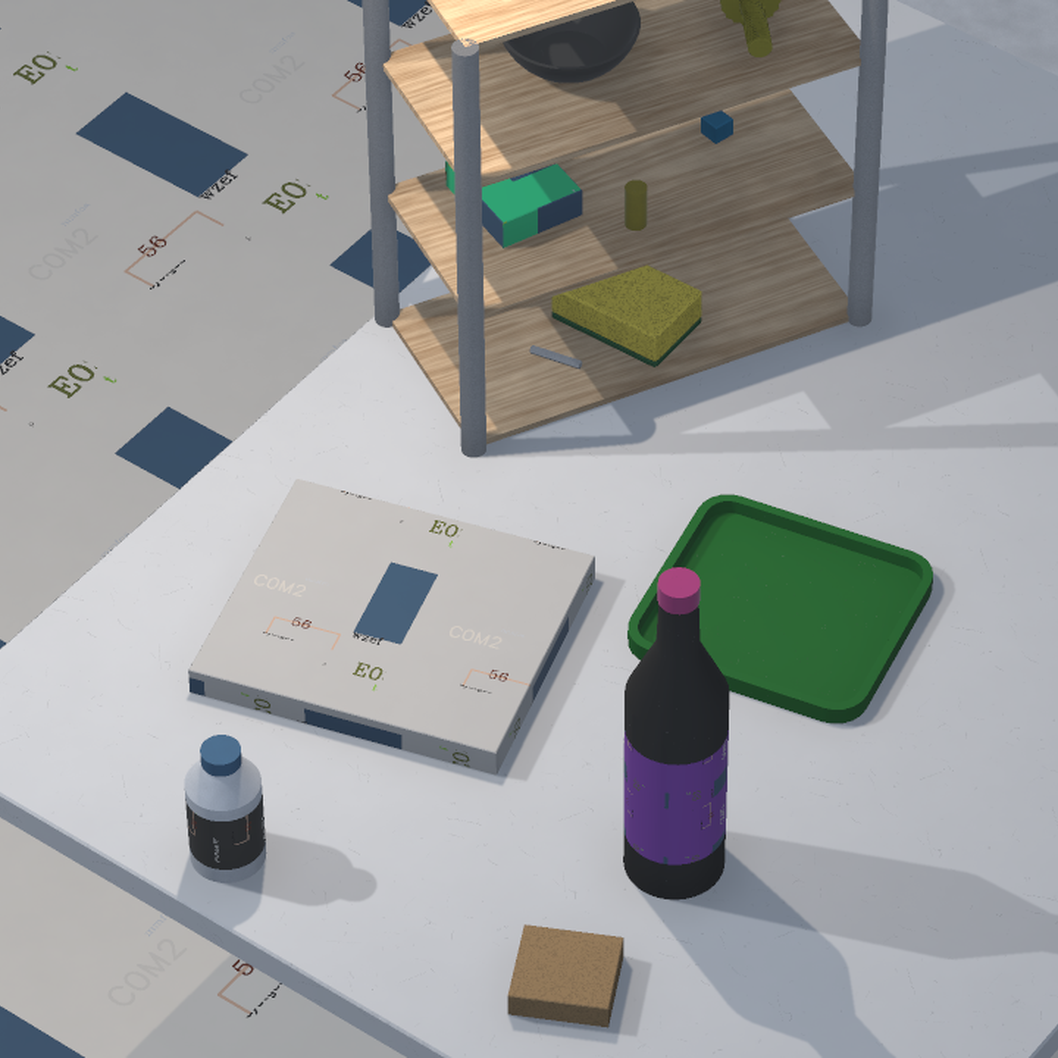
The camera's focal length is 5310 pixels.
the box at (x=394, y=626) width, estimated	0.26 m
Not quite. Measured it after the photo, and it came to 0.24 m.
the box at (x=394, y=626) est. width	0.24 m
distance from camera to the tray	3.88 m
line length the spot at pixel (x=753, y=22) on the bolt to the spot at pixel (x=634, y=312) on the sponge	0.27 m
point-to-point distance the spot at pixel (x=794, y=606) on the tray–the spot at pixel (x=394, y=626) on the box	0.29 m
